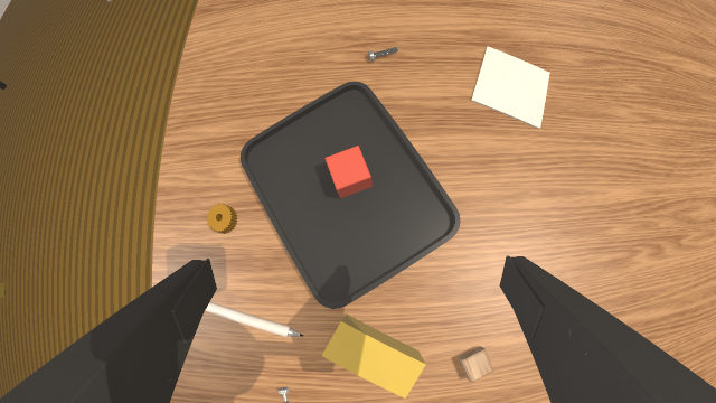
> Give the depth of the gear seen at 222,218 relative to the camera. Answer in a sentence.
I'd say 28.8 cm.
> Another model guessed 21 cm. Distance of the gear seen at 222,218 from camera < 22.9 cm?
no
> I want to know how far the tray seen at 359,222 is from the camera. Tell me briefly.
Close to 29 cm.
